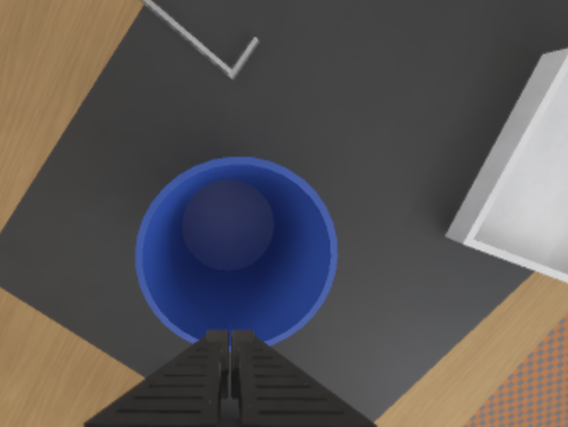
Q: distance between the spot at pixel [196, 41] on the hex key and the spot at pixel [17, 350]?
Approx. 224 mm.

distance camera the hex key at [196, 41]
Approx. 233 mm.

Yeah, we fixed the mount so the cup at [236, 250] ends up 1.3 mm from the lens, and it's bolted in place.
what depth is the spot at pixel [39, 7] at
Approx. 218 mm.

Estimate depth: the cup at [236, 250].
I think there's been a mix-up: it looks like 256 mm, not 1.3 mm.

